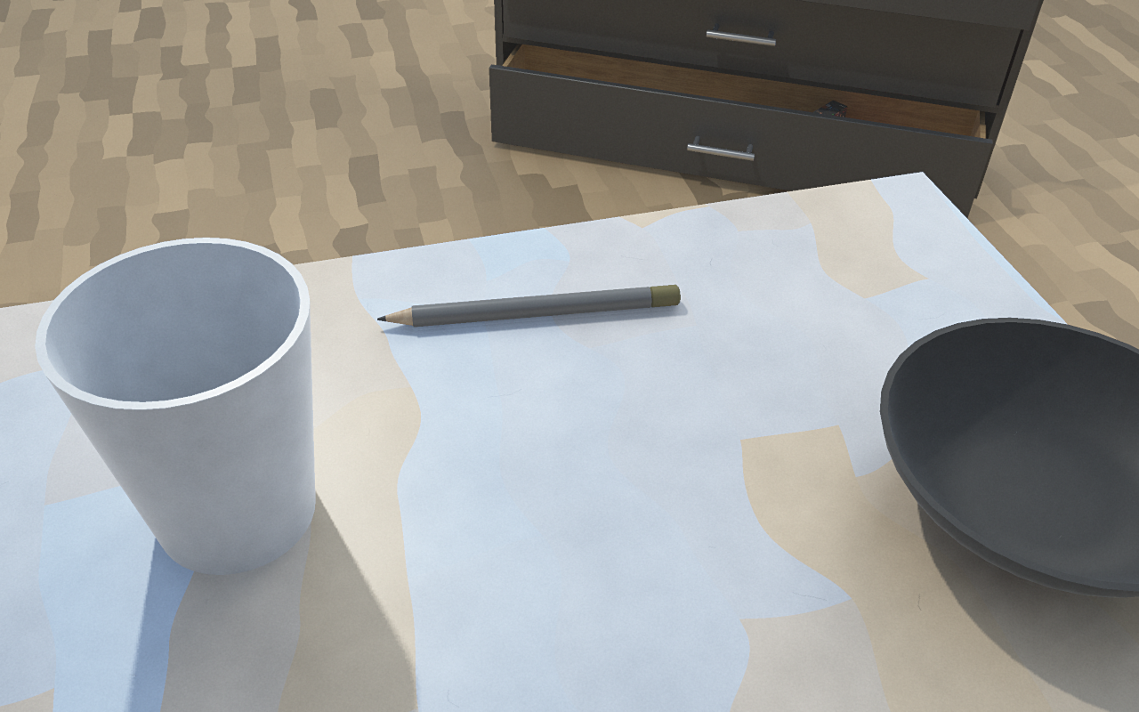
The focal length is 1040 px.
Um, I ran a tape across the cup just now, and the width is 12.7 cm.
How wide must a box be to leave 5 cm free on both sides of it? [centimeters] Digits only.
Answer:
22.7
